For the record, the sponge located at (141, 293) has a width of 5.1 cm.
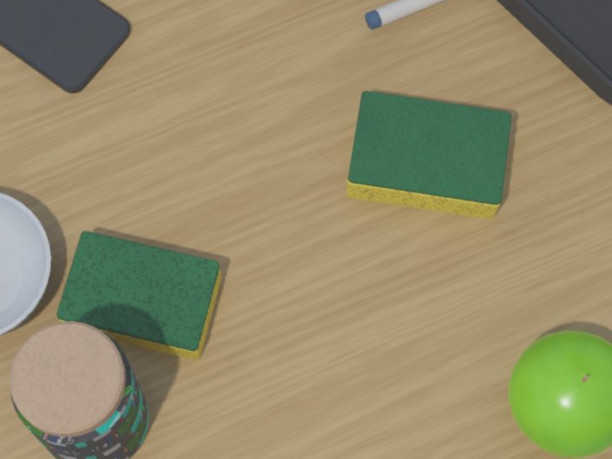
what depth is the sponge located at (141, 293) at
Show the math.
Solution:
True size ~ 5.1 cm (as stated)
Opposite edges: (127, 343), (150, 245)
Apparent size = sqrt((150 - 127)**2 + (343 - 245)**2) = 101 px
Focal length ~ 1420 px
Depth = focal length * true size / apparent size = 1420 * 5.1 / 101 = 71.7 cm
